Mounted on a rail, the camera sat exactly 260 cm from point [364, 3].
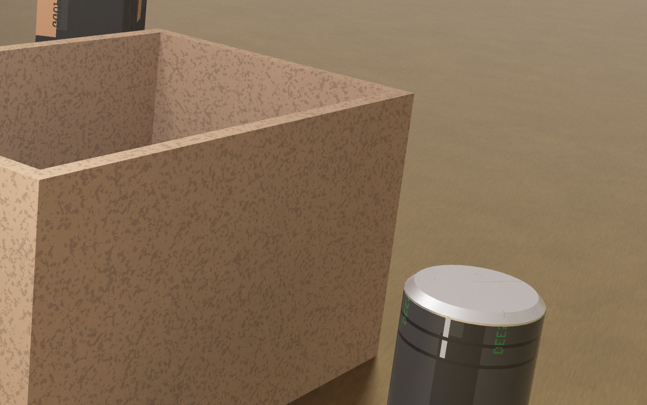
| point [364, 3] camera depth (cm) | 260 |
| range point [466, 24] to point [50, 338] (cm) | 196.4 |
